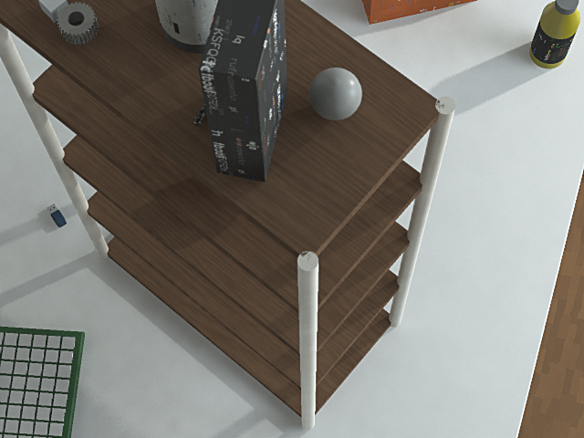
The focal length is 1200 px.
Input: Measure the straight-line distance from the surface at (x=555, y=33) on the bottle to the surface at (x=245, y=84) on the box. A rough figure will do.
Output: around 92 centimeters
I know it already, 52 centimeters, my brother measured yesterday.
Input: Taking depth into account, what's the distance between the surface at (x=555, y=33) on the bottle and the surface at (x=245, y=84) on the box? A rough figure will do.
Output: 52 centimeters
